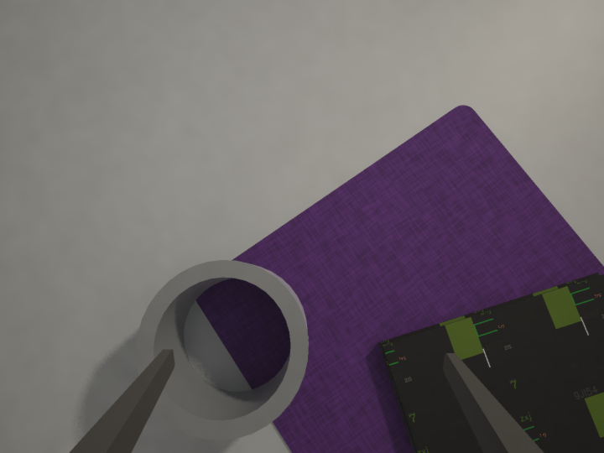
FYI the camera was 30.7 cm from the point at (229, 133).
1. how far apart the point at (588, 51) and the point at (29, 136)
approximately 51.8 cm
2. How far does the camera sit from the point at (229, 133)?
30.7 cm
